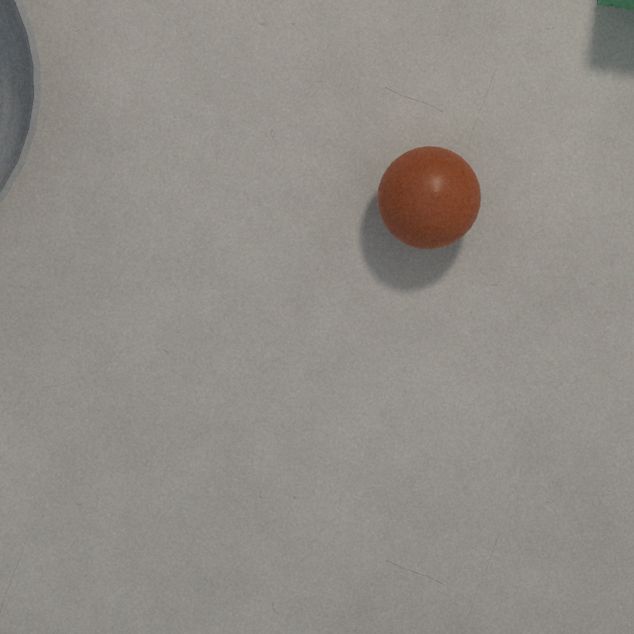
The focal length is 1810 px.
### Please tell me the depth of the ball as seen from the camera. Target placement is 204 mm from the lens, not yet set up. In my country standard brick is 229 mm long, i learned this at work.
801 mm

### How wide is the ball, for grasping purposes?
46 mm

